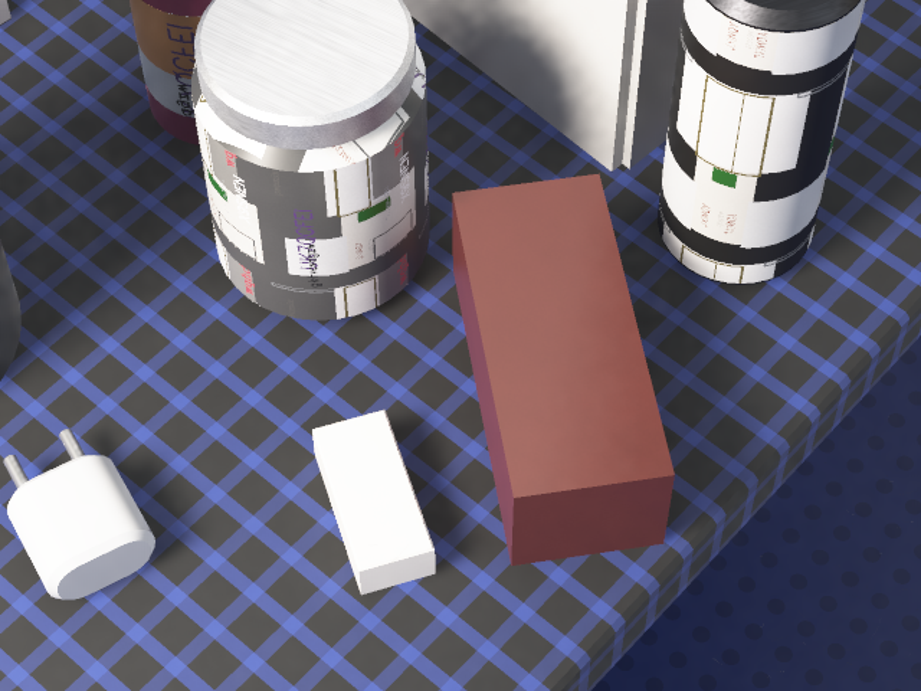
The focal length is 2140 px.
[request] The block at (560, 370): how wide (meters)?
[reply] 0.055
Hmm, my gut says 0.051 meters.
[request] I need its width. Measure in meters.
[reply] 0.055
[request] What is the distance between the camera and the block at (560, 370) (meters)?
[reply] 0.651
